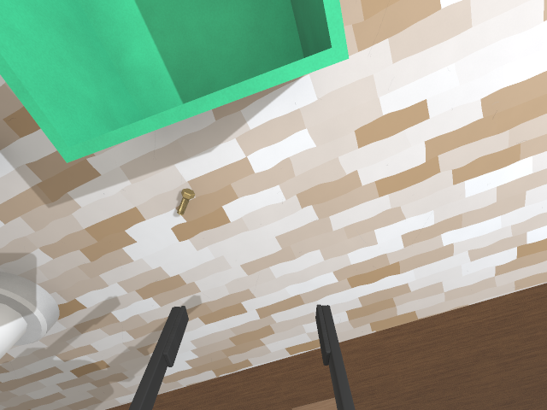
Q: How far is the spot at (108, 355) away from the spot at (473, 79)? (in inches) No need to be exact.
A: 18 inches.
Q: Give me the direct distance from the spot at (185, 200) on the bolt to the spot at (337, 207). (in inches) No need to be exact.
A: 5 inches.
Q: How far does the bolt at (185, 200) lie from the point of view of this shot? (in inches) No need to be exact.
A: 8 inches.
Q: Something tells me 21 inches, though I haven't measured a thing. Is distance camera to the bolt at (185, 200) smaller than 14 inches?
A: Yes.
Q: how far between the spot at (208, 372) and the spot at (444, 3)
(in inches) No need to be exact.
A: 17 inches.
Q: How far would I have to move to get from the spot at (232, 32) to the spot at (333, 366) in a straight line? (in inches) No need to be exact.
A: 8 inches.
